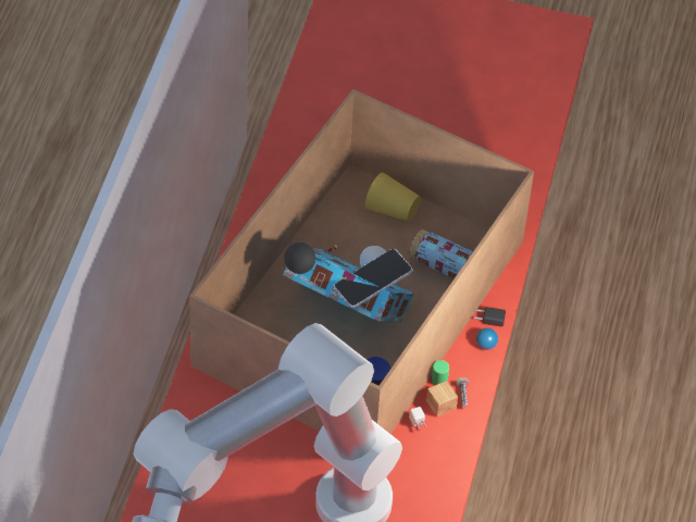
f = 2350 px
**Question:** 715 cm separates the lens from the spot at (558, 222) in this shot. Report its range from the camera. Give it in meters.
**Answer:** 7.15 m

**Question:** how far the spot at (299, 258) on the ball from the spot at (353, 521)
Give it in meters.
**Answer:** 0.65 m

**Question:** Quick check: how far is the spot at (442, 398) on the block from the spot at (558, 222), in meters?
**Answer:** 1.64 m

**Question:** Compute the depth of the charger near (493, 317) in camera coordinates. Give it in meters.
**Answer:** 5.82 m

